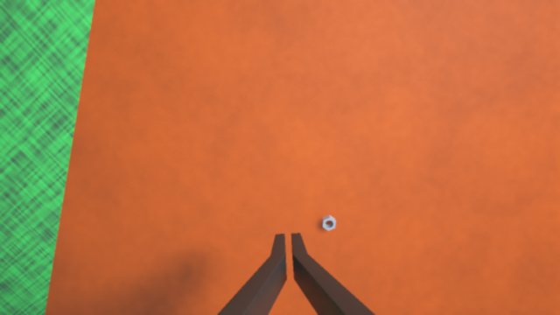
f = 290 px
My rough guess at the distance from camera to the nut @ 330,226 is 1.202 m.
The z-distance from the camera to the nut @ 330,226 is 0.228 m.
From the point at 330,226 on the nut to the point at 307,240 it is 0.022 m.
